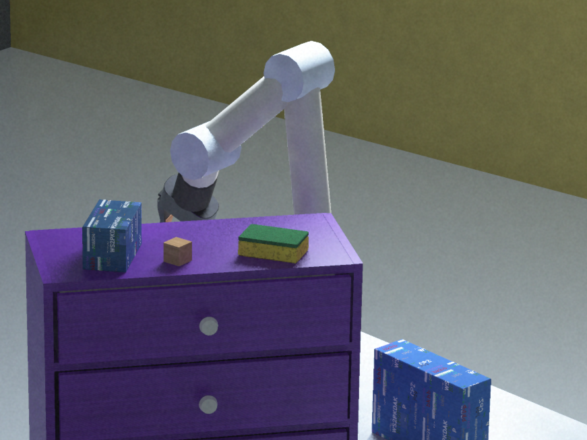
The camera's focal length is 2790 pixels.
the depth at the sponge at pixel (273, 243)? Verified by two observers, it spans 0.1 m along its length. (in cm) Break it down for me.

Actual size ≈ 10.0 cm (your figure)
Edge pixels: (238, 238), (308, 248)
Size in pixels = sqrt((308 - 238)^2 + (248 - 238)^2) = 71 px
Distance = focal length * actual size / size in pixels = 2790 * 10.0 / 71 = 393.0 cm
